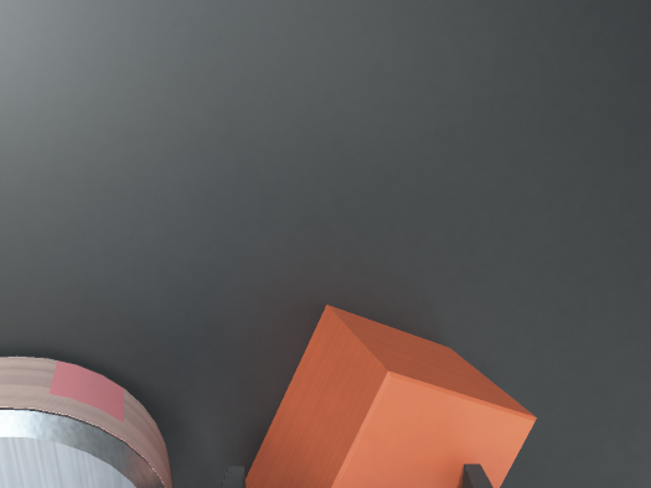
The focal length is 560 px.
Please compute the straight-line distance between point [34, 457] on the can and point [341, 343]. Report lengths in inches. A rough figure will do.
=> 3 inches
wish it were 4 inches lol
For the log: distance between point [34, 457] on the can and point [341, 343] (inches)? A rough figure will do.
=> 3 inches
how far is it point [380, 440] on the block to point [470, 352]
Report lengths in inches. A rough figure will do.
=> 3 inches
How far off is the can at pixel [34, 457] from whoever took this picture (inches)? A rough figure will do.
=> 5 inches
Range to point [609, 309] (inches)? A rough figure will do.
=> 8 inches
